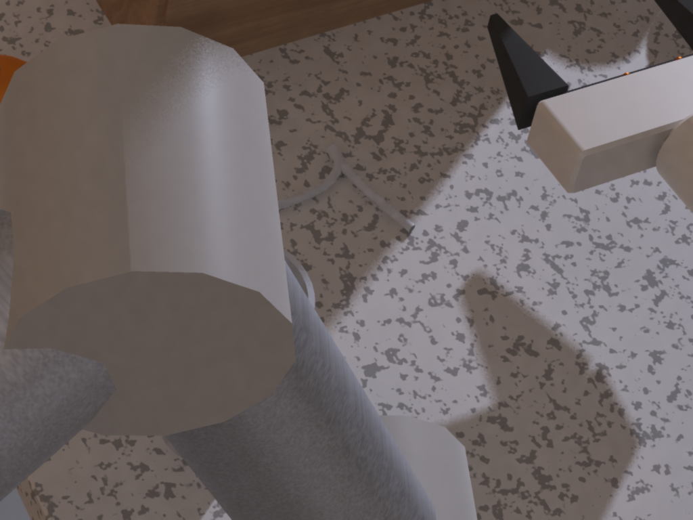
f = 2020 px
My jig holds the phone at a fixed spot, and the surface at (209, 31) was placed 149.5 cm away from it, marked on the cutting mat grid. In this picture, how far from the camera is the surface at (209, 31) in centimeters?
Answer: 149.5 cm
